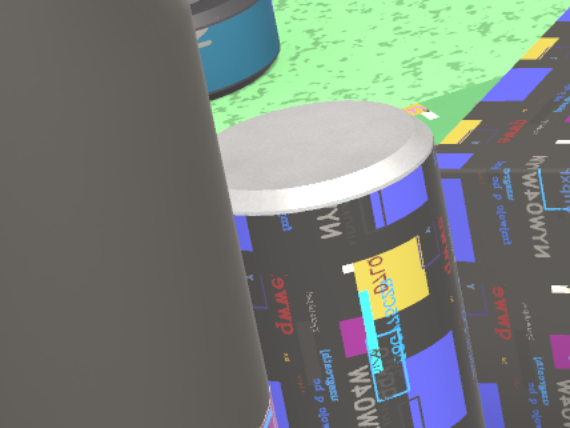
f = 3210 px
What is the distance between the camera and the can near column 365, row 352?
Along the camera's viewing axis, the can near column 365, row 352 is 31.6 in out.

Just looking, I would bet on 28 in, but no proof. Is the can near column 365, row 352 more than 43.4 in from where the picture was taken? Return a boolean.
false

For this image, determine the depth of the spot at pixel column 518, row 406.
The distance between the lens and the spot at pixel column 518, row 406 is 35.9 in.

